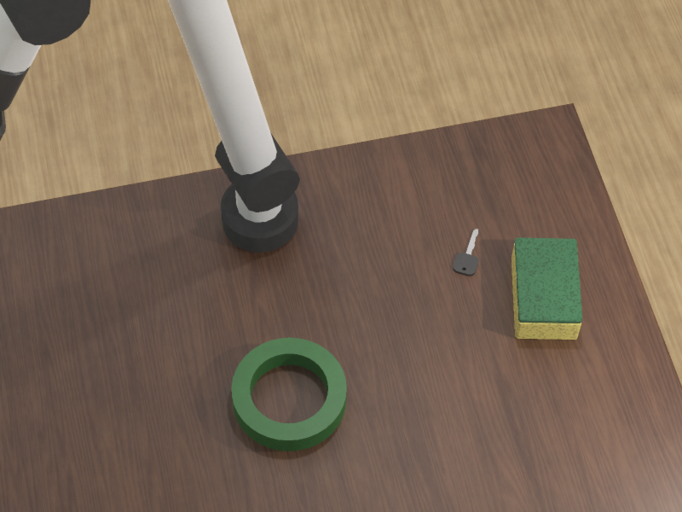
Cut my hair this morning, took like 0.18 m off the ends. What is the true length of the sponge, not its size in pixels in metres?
0.1
